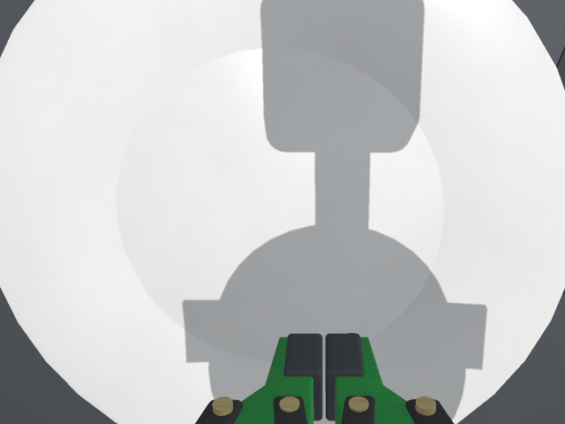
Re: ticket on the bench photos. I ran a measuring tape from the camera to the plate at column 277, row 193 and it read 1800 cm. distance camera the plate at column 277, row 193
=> Roughly 24 cm. The 1800 cm figure must have the wrong number or unit.
